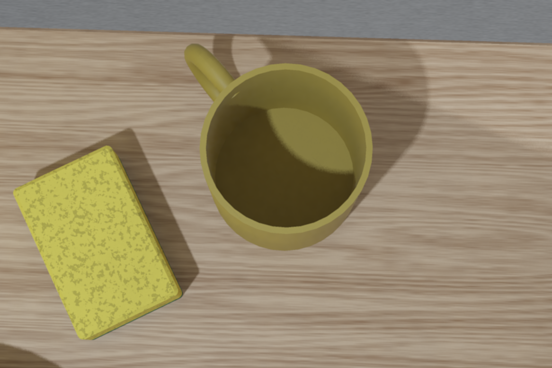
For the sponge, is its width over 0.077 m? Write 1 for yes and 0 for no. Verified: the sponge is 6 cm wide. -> 0
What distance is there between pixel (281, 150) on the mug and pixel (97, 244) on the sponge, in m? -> About 0.119 m
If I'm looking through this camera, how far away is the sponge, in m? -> About 0.627 m
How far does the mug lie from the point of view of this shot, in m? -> About 0.667 m
